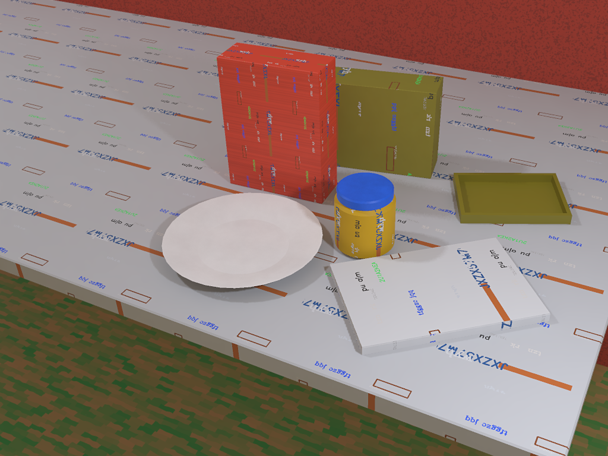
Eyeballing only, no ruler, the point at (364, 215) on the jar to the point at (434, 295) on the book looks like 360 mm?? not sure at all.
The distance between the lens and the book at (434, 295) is 969 mm.
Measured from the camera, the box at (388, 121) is 1185 mm away.
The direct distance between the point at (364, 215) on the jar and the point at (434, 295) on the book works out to 139 mm.
